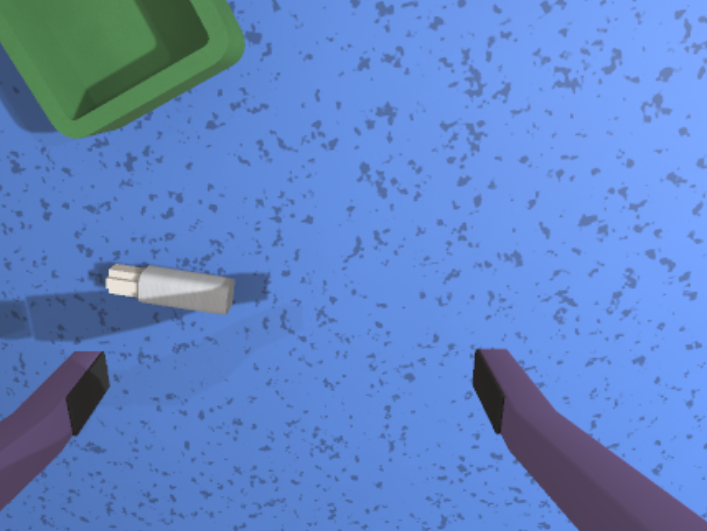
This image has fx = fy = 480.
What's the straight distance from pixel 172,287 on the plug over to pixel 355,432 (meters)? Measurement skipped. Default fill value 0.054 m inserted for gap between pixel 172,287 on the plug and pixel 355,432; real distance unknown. 0.117 m
